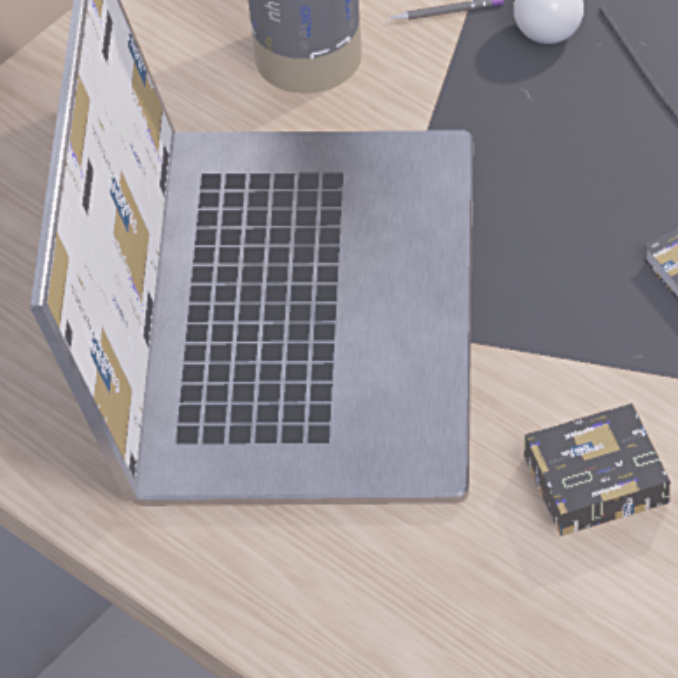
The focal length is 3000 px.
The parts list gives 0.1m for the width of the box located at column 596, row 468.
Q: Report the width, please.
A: 0.1m
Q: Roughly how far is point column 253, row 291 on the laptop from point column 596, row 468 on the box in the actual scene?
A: 0.36m
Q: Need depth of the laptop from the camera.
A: 2.59m
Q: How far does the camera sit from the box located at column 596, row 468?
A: 2.44m
